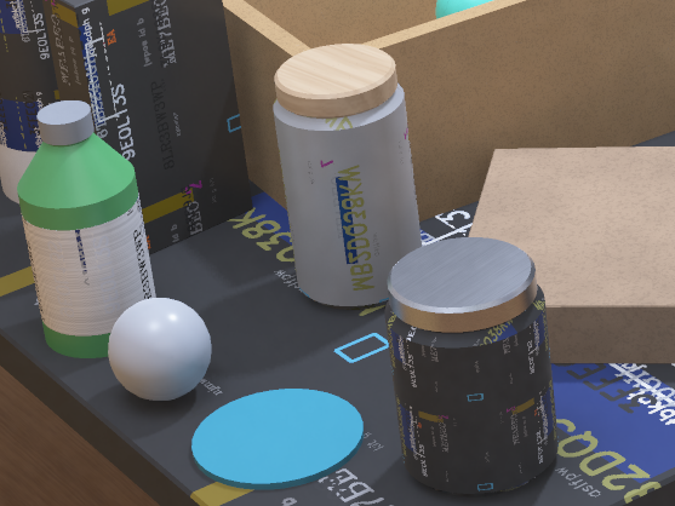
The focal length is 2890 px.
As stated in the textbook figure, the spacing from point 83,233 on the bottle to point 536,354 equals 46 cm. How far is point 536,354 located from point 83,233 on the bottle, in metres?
0.46m
